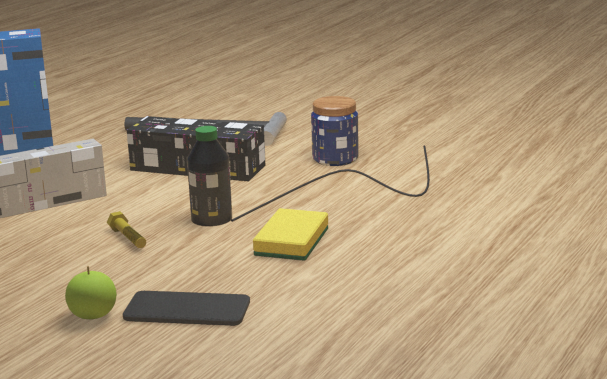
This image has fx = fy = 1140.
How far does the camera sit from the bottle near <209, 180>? The range from the camera to the bottle near <209, 180> is 5.2ft.
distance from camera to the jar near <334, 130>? The camera is separated from the jar near <334, 130> by 5.9ft.
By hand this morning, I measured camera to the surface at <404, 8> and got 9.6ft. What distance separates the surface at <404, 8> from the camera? The surface at <404, 8> is at a depth of 9.6ft.
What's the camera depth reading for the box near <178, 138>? The box near <178, 138> has a depth from the camera of 5.9ft.
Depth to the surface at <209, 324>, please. Measured from the camera, the surface at <209, 324> is 4.4ft away.
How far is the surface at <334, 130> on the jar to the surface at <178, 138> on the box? Taking depth into account, the surface at <334, 130> on the jar and the surface at <178, 138> on the box are 0.8ft apart.
